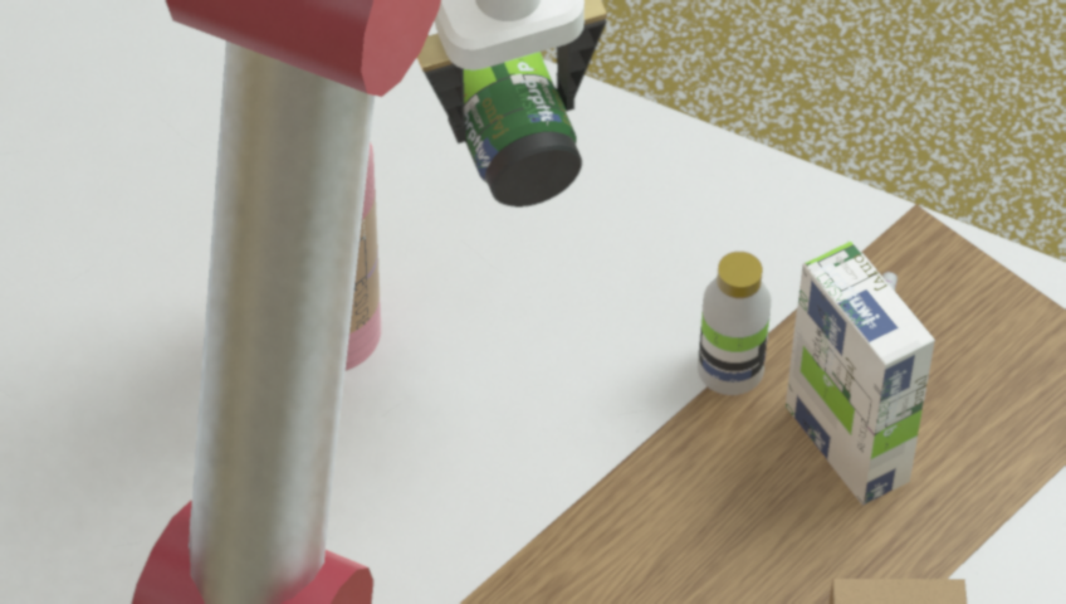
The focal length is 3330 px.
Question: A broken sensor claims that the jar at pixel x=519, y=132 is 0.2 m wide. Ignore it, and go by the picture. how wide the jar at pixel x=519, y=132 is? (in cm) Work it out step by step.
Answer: Distance ≈ 209.7 cm
Opposite edges: (469, 150), (564, 110)
Span in the image = √((564 − 469)² + (150 − 110)²) = 103 px
Actual span = distance × span in the image ÷ focal length = 209.7 × 103 ÷ 3330 = 6.5 cm
